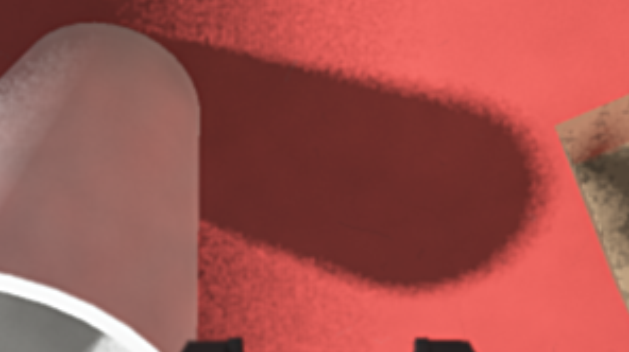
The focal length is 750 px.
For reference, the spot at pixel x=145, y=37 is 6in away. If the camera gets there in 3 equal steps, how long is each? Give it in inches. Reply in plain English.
That would be 2in.
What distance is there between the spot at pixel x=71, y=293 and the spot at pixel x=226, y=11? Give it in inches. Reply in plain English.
A straight line from the spot at pixel x=71, y=293 to the spot at pixel x=226, y=11 would be 3in long.
